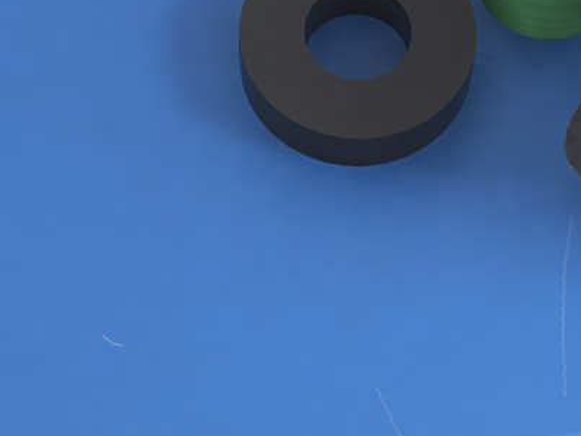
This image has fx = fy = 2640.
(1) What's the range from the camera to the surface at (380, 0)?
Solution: About 0.794 m
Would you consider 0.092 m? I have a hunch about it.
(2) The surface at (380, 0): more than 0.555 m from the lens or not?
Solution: Yes
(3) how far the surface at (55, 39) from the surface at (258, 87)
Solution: About 0.07 m
